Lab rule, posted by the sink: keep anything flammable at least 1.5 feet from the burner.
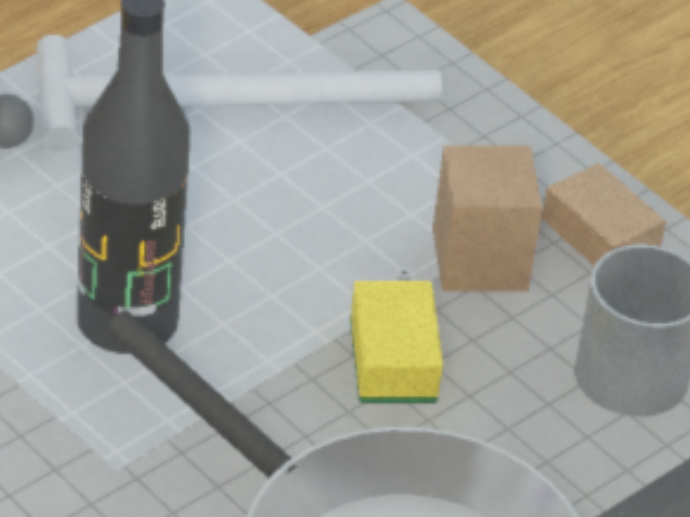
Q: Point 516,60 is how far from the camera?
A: 12.9 feet
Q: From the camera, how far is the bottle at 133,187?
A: 7.5 feet
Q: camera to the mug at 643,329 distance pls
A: 7.7 feet
